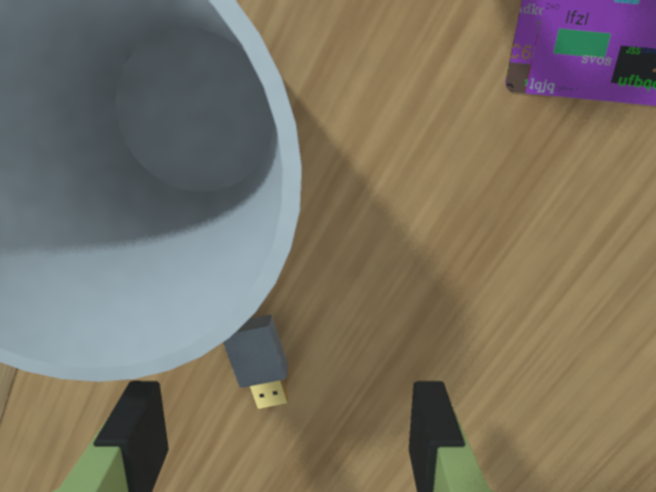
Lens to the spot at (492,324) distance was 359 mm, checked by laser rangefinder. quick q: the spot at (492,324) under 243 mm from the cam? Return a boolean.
false
